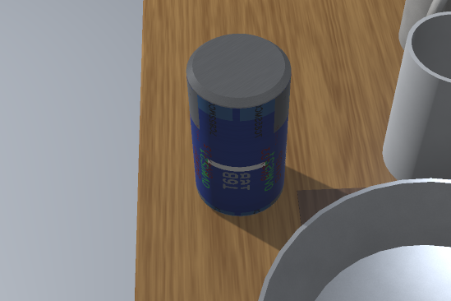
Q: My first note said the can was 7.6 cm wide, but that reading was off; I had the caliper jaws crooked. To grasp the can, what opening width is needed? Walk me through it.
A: Distance ≈ 47.8 cm
Edges: (190, 125), (287, 125)
Size in the image = 287 - 190 = 97 px
Focal length ≈ 740 px
Physical size = distance × size in the image / focal length = 47.8 × 97 / 740 = 6.3 cm
